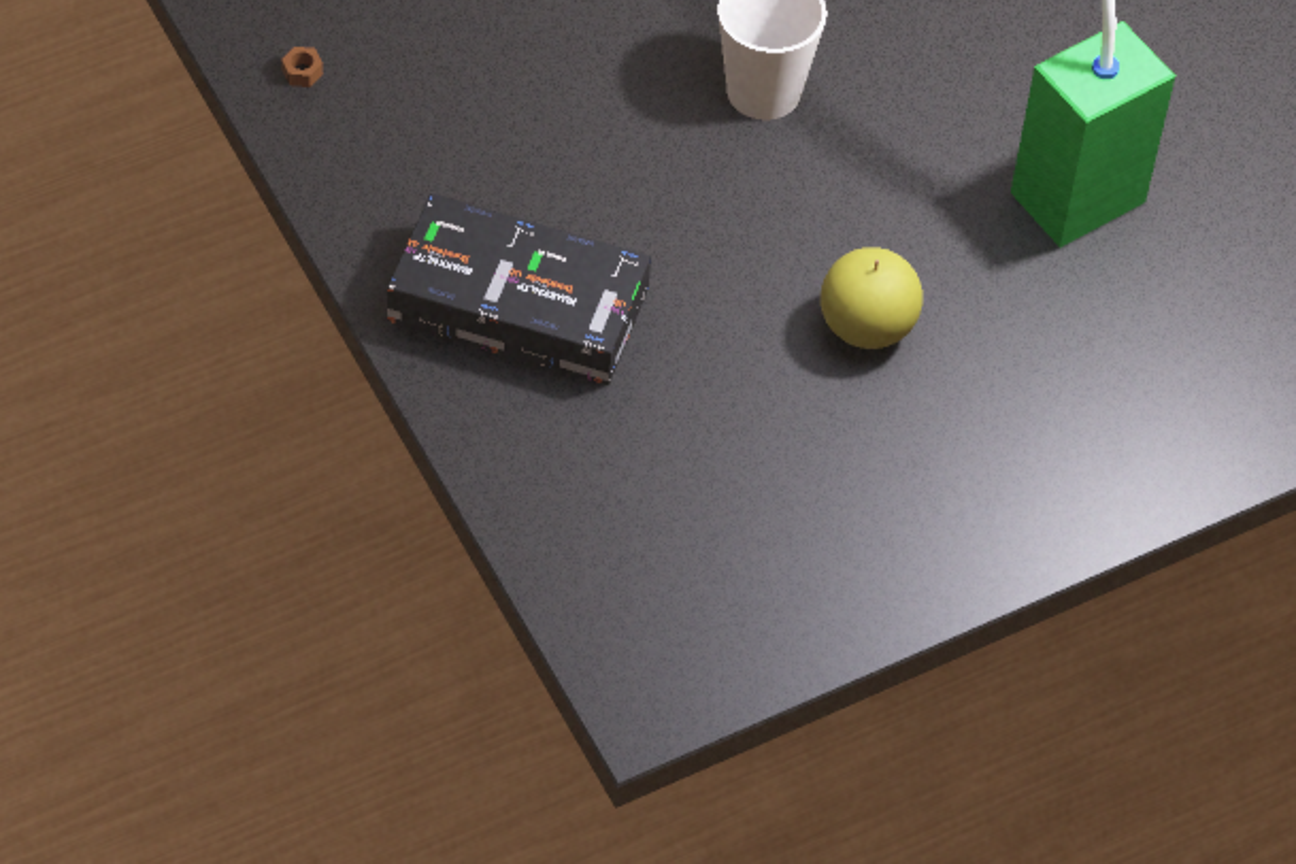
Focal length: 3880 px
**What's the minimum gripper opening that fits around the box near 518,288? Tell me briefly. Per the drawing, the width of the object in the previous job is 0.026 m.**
Close to 0.09 m.

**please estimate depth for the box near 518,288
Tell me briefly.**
Depth: 2.63 m.

